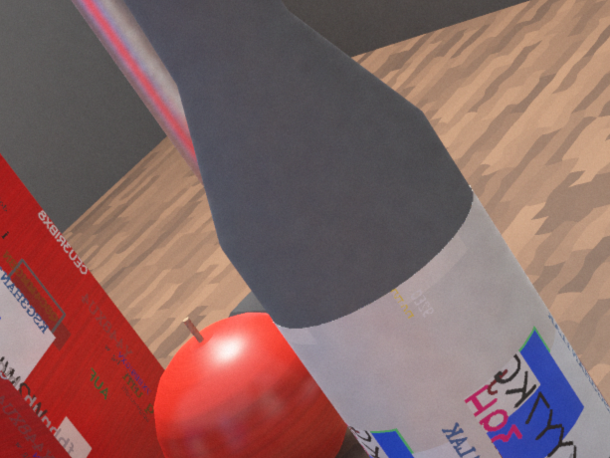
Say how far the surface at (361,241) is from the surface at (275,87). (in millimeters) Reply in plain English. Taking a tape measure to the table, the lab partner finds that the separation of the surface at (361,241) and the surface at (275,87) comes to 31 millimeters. According to the information above, 31 millimeters.
